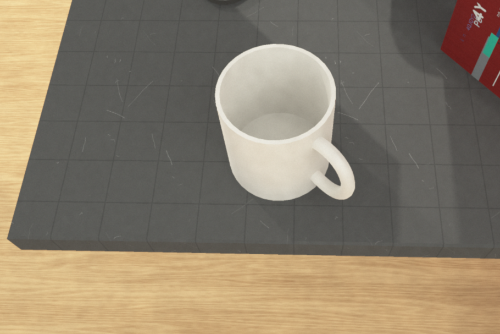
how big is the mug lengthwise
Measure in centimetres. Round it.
12
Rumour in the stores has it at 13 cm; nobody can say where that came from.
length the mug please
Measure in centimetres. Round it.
12
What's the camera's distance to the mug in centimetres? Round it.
48
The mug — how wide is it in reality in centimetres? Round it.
8
